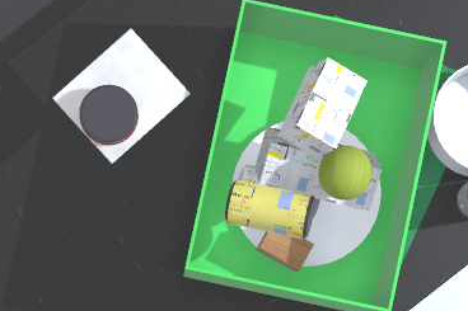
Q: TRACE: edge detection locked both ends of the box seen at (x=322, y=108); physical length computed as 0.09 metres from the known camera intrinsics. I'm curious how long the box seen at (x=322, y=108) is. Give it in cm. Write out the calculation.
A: True size = 9.0 cm (from the question)
So the length is 9.0 cm.
